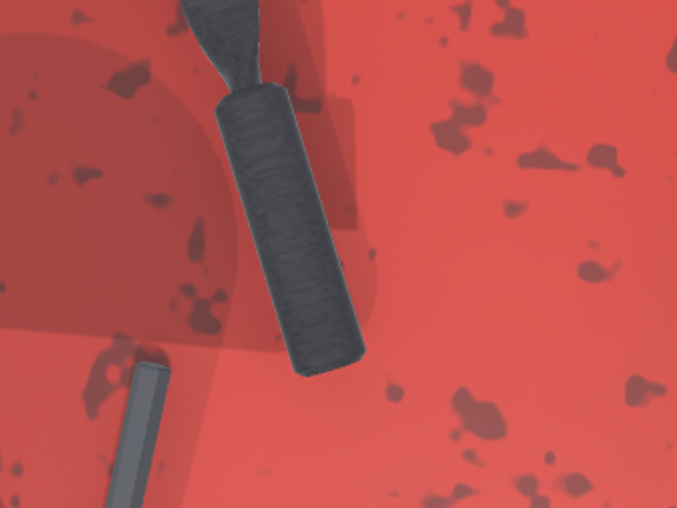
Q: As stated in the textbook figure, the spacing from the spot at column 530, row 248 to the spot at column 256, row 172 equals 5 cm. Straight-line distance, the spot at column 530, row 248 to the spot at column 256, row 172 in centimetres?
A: 5 cm
